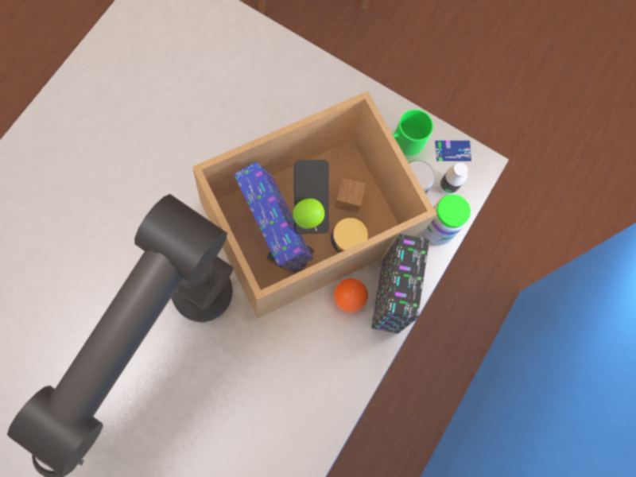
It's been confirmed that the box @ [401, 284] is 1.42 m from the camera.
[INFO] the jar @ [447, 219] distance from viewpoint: 1.53 m
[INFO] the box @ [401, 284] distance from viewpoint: 1.42 m
